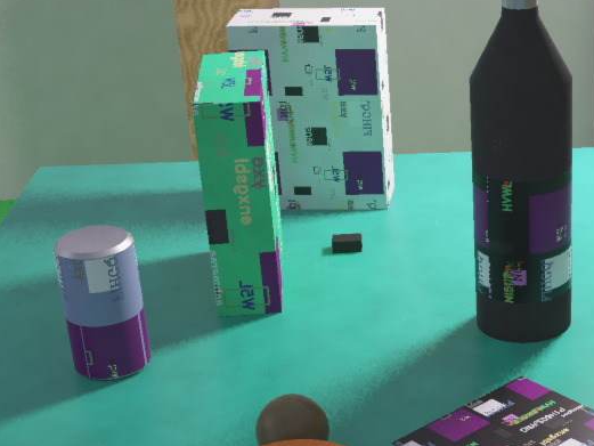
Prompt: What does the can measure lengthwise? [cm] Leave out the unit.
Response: 13

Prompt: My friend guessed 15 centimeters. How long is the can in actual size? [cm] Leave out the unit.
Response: 13

